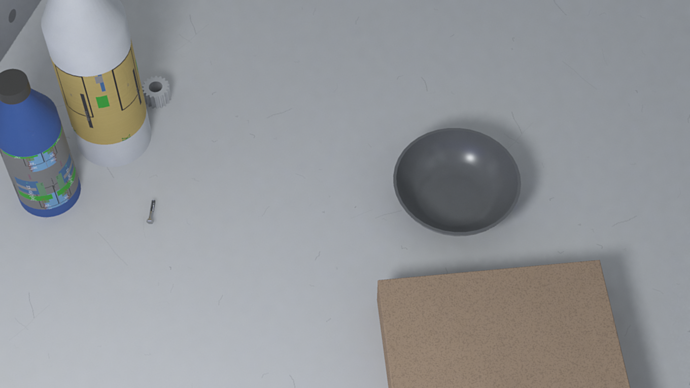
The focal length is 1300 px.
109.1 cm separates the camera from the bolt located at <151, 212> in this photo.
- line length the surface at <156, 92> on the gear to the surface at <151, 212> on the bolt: 11.7 cm
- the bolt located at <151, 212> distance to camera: 109.1 cm
